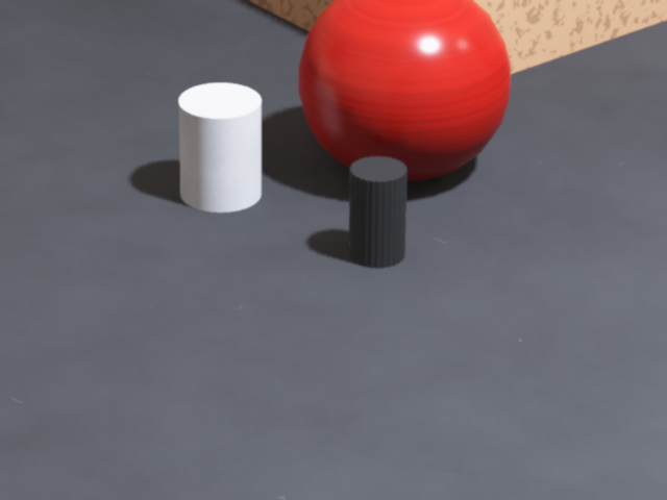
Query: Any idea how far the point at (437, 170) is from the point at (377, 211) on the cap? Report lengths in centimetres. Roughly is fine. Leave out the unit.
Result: 5
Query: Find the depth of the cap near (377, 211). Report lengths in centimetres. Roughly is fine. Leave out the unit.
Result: 87
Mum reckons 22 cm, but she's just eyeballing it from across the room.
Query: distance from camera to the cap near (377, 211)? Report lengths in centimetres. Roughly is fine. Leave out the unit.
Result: 87
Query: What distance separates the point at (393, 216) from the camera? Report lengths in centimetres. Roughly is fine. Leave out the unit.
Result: 87
